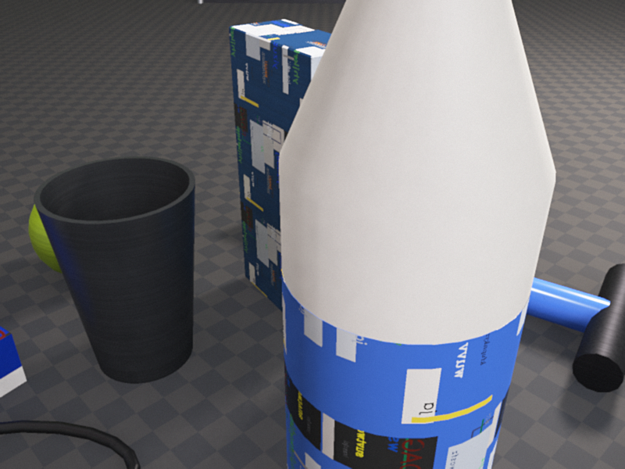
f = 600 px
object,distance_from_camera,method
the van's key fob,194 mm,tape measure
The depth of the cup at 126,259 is 299 mm.
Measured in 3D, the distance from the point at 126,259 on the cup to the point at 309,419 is 151 mm.
